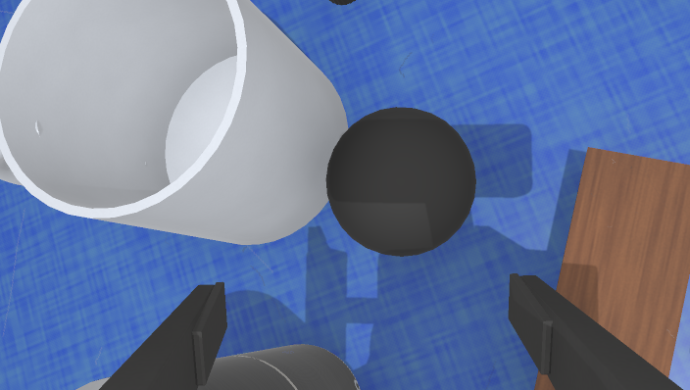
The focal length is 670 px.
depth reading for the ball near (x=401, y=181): 23 cm
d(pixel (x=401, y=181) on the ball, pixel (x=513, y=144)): 7 cm
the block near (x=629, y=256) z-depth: 22 cm
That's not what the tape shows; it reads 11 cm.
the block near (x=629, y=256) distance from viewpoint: 11 cm
